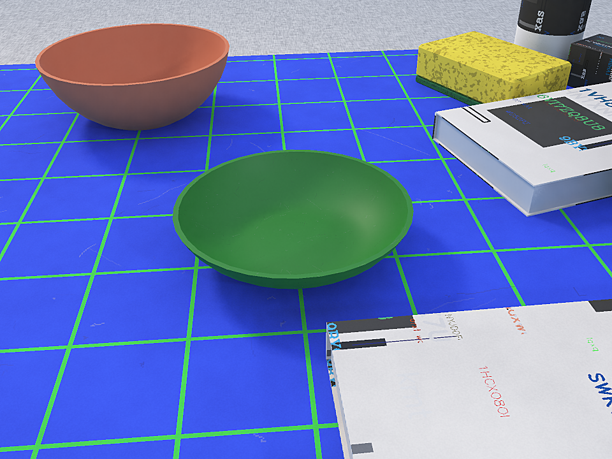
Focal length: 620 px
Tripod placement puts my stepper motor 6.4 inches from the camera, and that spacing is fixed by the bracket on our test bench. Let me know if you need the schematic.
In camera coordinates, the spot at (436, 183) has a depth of 16.7 inches.
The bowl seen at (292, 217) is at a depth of 15.1 inches.
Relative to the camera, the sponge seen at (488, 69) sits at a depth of 19.9 inches.
